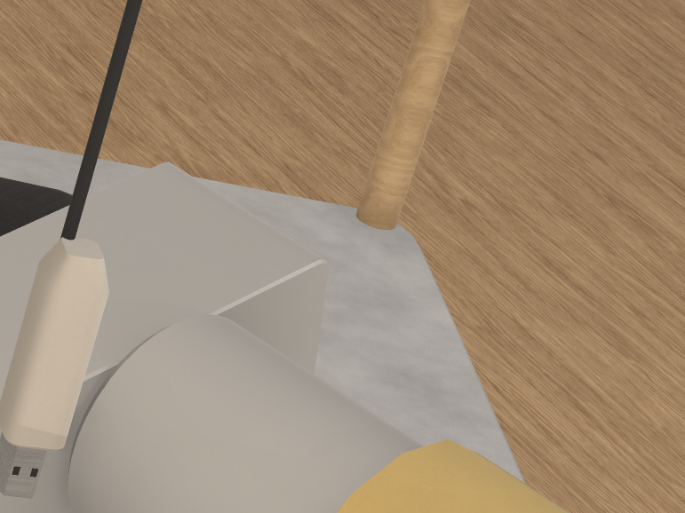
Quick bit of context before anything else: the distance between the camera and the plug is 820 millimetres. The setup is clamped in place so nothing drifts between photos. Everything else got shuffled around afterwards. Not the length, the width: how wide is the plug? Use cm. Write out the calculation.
Depth = 82.0 cm (your figure)
Edge pixels: (12, 357), (83, 377)
Apparent size = √((83 − 12)² + (377 − 357)²) = 74 px
Focal length ≈ 3380 px
Physical size = depth × apparent size / focal length = 82.0 × 74 / 3380 = 1.8 cm
